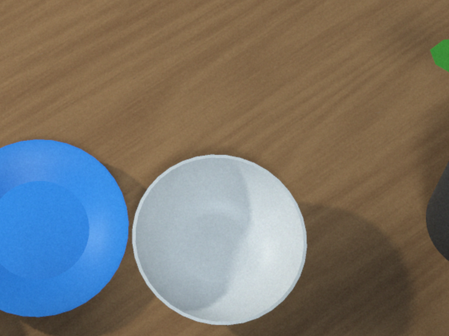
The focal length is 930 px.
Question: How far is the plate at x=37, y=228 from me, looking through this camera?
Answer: Somewhere near 91.8 centimetres.

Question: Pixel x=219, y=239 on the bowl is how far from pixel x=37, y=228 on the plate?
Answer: I'd say 17.9 centimetres.

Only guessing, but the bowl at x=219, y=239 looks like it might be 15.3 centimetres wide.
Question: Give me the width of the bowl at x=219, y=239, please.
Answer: That'd be about 16.2 centimetres.

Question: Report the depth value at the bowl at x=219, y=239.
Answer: I'd say 91.3 centimetres.

